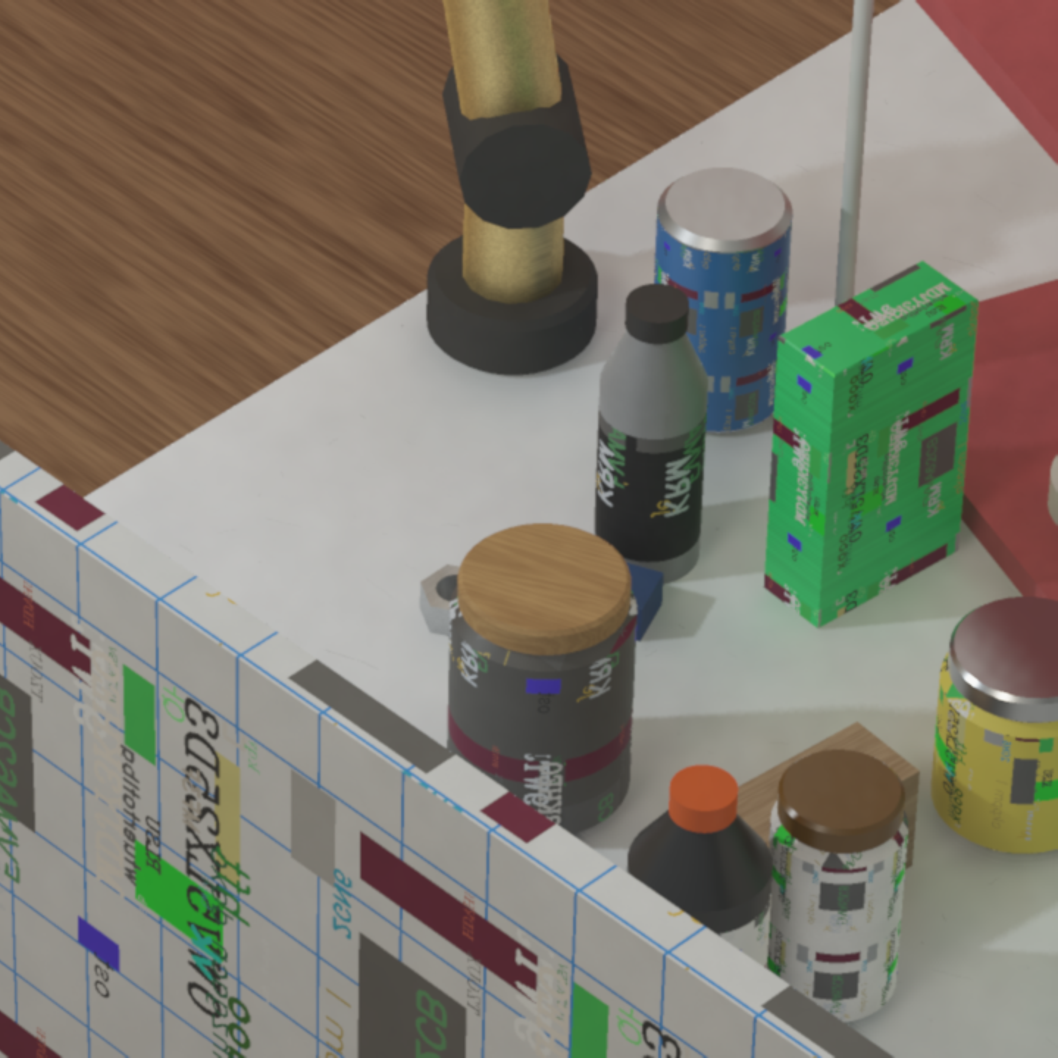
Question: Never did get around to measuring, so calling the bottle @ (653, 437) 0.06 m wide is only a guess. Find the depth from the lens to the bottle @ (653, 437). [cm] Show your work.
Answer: Actual size ~ 5.0 cm
Opposite edges: (599, 431), (704, 435)
Apparent size = sqrt((704 - 599)**2 + (435 - 431)**2) = 105 px
Focal length ~ 7140 px
Depth = focal length * actual size / apparent size = 7140 * 5.0 / 105 = 340.0 cm
